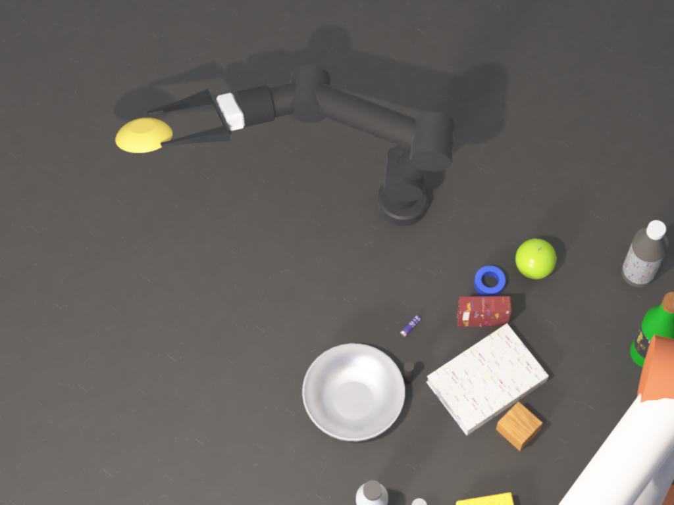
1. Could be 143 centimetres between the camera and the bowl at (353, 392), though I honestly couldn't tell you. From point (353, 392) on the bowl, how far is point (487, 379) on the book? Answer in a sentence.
The 3D distance between point (353, 392) on the bowl and point (487, 379) on the book comes to 23 centimetres.
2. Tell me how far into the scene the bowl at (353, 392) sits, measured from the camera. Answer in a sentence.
Along the camera's viewing axis, the bowl at (353, 392) is 260 centimetres out.
